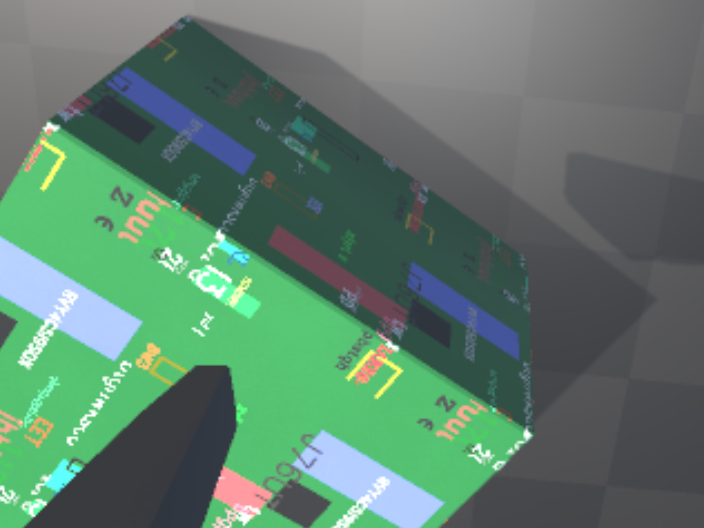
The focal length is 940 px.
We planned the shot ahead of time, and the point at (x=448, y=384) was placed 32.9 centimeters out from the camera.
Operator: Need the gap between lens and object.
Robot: 32.9 centimeters.
